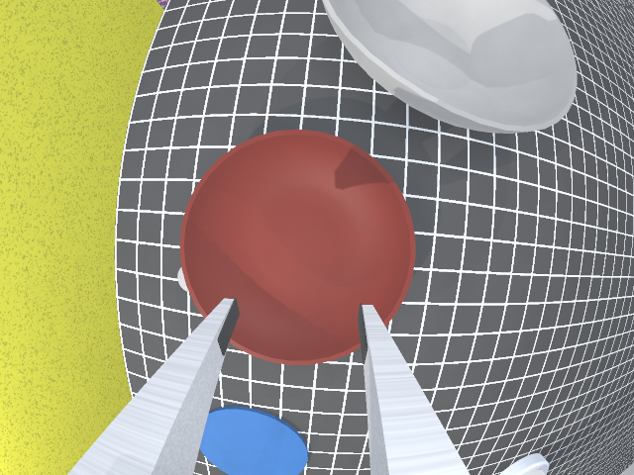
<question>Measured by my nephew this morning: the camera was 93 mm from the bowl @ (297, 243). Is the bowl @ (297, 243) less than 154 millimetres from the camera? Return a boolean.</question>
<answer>true</answer>
